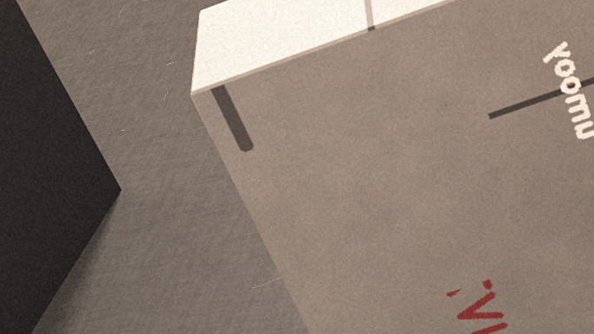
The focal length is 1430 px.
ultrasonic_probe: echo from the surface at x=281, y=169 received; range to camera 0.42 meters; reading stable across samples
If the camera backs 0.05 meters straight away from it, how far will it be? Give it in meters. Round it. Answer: That would be 0.47 meters.
